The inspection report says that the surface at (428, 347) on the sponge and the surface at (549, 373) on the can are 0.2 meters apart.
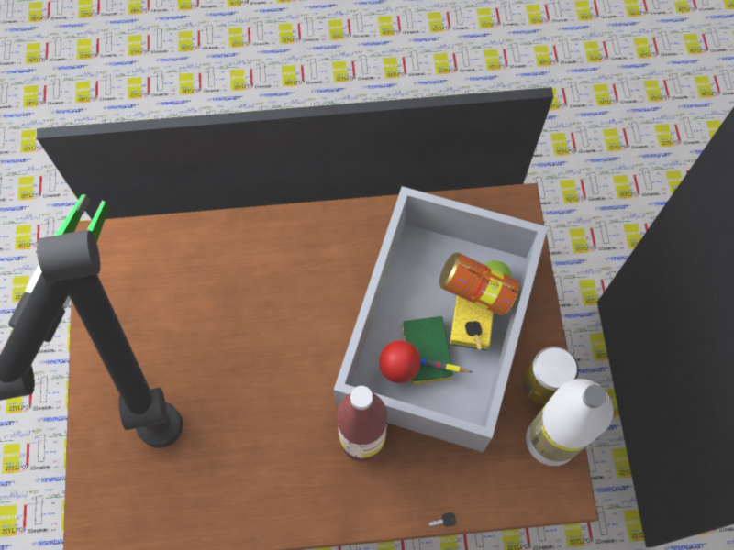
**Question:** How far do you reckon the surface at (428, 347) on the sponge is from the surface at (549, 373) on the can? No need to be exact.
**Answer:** 0.2 meters

